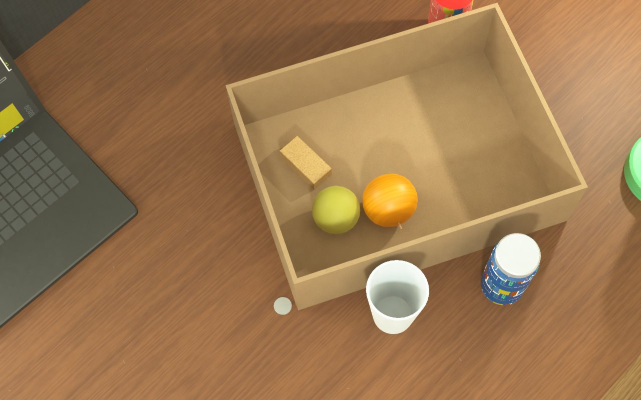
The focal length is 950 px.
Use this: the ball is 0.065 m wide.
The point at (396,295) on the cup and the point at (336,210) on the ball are 0.144 m apart.
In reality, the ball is 0.065 m wide.
